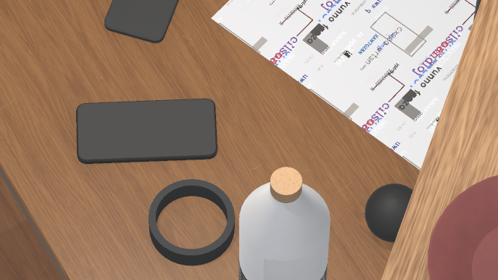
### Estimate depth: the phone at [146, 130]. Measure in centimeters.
approx. 277 cm

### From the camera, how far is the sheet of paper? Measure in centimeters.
approx. 282 cm

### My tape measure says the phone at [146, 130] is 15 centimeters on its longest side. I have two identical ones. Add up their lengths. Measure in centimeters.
30 cm

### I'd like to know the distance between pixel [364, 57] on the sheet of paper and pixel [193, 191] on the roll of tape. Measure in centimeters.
approx. 25 cm

